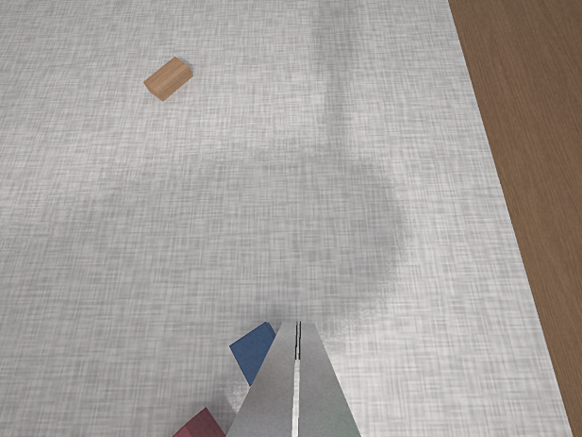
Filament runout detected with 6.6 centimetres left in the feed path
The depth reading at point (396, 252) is 31.2 centimetres.
